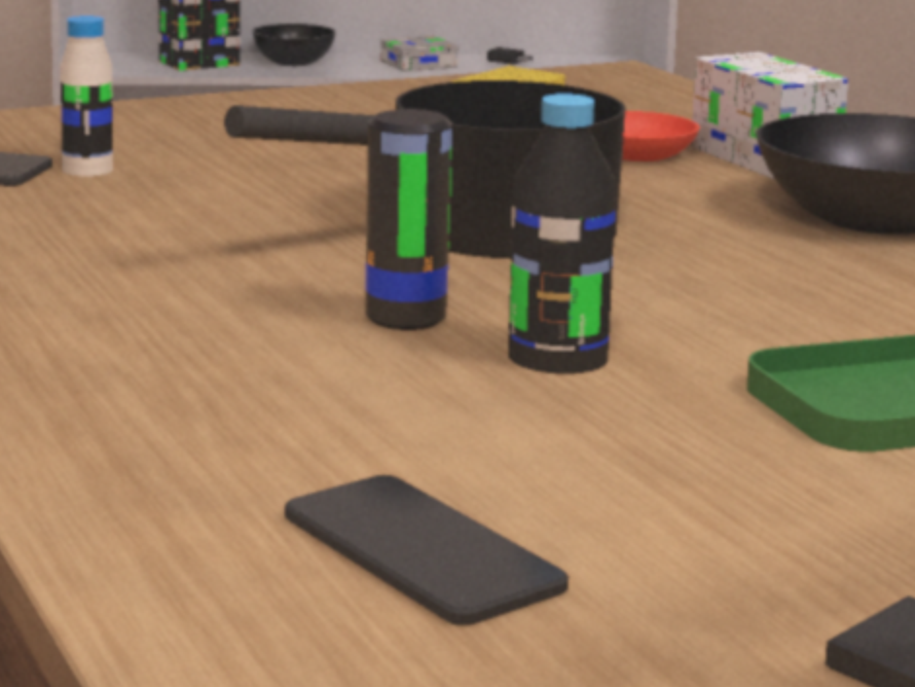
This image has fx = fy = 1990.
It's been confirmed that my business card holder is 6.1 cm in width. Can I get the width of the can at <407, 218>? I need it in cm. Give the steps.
Distance ≈ 125.2 cm
Opposite edges: (366, 219), (447, 220)
Span in the image = √((447 - 366)² + (220 - 219)²) = 81 px
Physical span = distance · span in the image / focal length = 125.2 · 81 / 1990 = 5.1 cm
